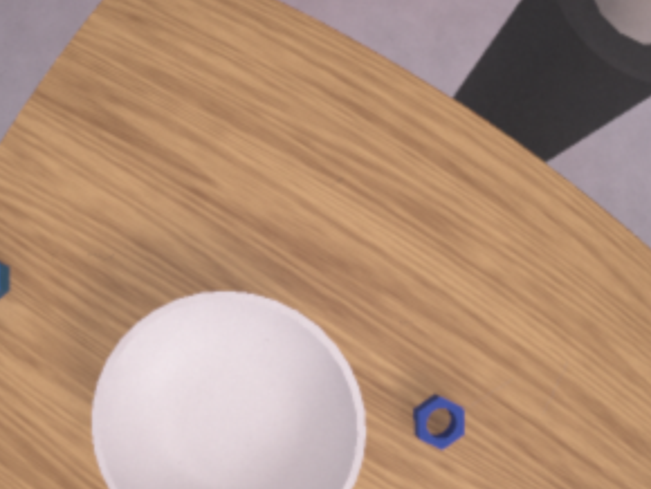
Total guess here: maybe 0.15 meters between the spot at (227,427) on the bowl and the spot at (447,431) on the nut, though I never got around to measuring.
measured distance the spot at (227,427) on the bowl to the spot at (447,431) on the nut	0.091 meters.
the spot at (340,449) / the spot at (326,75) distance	0.158 meters.
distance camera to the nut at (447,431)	0.216 meters.
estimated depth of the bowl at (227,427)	0.212 meters.
